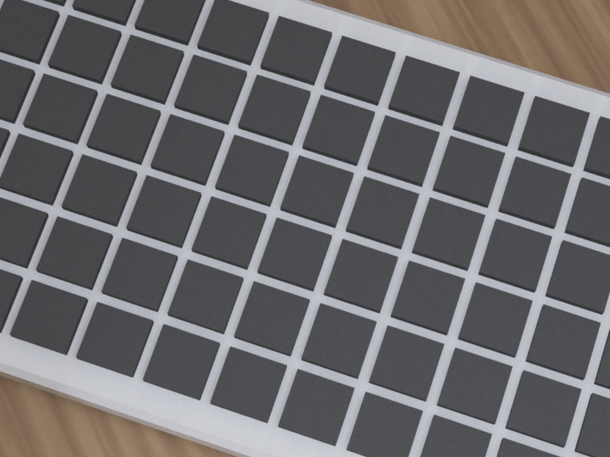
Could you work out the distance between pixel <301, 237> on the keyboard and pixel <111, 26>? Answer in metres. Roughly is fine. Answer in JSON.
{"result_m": 0.08}
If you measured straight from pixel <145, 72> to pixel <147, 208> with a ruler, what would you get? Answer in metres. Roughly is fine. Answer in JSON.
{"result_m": 0.04}
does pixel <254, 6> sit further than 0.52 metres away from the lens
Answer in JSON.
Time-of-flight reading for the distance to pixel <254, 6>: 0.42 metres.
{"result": false}
